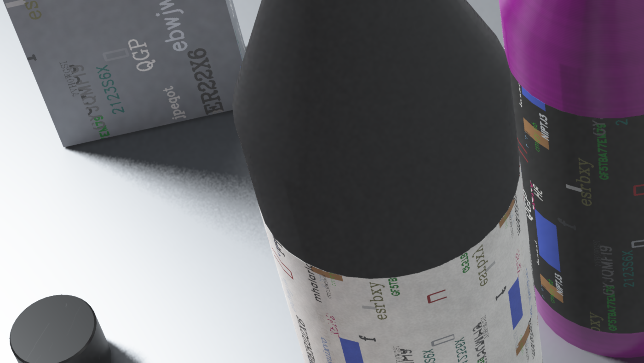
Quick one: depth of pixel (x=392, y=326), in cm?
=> 47.7 centimeters.
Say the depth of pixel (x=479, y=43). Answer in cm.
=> 44 centimeters.
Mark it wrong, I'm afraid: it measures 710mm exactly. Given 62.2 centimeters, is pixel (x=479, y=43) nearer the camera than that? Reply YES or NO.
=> NO.
